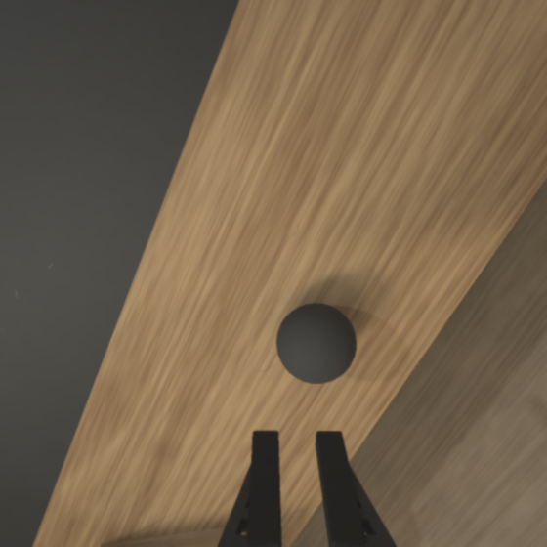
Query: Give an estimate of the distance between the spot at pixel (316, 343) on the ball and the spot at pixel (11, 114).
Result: ~164 millimeters
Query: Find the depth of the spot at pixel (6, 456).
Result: ~244 millimeters
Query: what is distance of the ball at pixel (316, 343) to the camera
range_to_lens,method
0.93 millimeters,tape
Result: Roughly 188 millimeters. The 0.93 millimeters figure must have the wrong number or unit.
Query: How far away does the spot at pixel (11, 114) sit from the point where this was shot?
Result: ~175 millimeters
